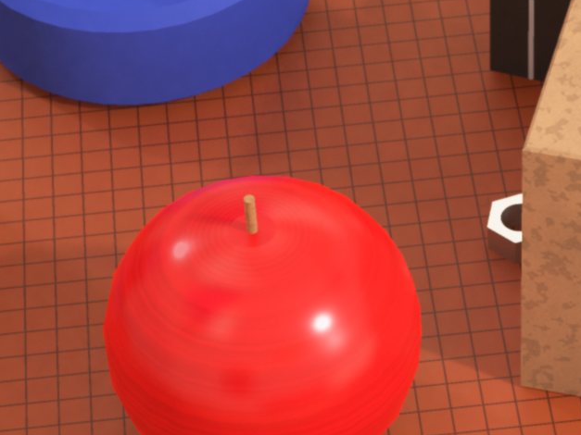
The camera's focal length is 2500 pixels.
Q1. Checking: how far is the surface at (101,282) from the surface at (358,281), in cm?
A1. 11.1

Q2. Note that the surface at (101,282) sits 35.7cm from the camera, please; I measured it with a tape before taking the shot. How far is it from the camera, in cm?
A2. 35.7

